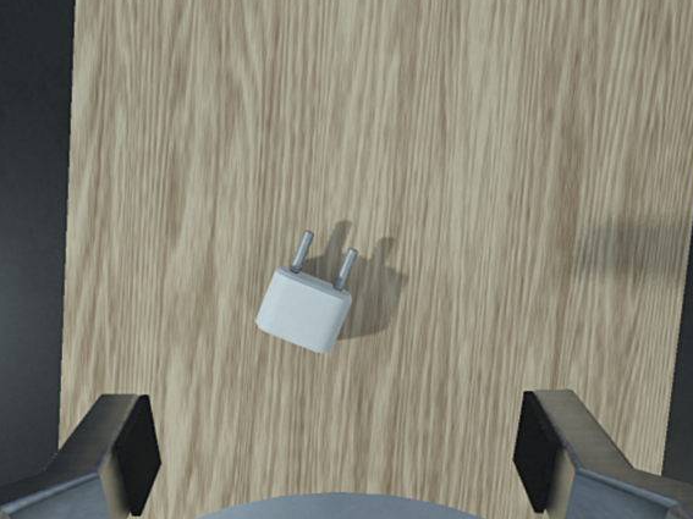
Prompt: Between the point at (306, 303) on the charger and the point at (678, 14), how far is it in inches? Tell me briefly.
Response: Looks like 7.5in.

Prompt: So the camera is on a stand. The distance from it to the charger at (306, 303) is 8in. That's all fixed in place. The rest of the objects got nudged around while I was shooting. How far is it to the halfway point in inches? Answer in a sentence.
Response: That would be 4in.

